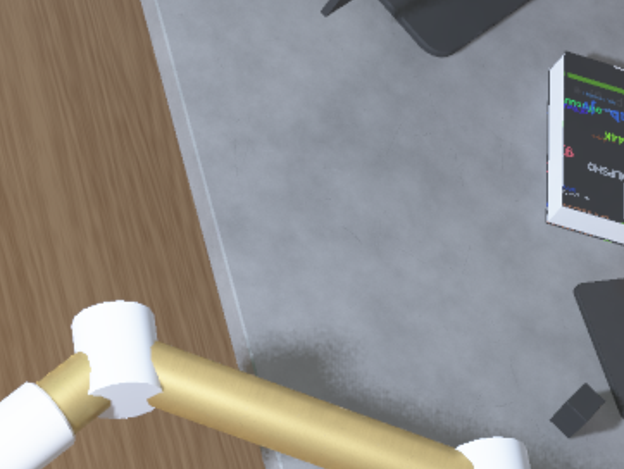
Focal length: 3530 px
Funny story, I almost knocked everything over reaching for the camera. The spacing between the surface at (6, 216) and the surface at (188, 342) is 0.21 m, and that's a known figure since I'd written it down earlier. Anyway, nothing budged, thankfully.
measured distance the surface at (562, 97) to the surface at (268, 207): 0.29 m
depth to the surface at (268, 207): 2.73 m
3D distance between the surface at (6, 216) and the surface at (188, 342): 0.21 m
